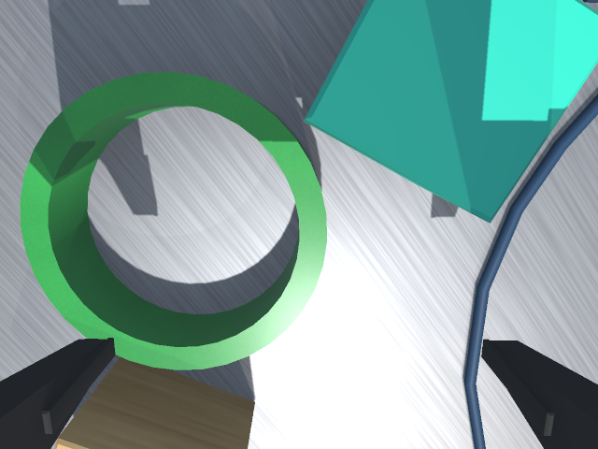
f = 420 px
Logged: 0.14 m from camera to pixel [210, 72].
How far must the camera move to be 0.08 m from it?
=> 0.06 m
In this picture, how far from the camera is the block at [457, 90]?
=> 0.081 m
